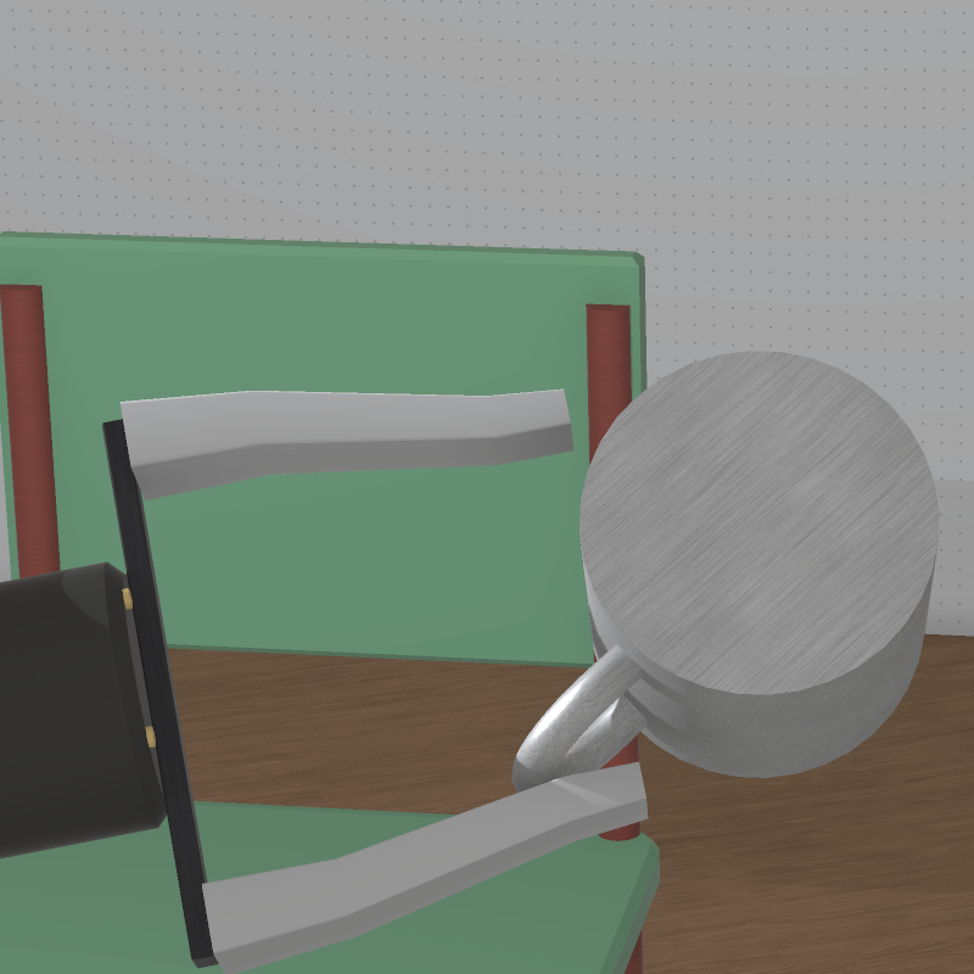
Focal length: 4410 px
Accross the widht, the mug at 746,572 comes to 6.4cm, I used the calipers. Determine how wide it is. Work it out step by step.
Real size ≈ 6.4 cm (from the question)
So the width is 6.4 cm.
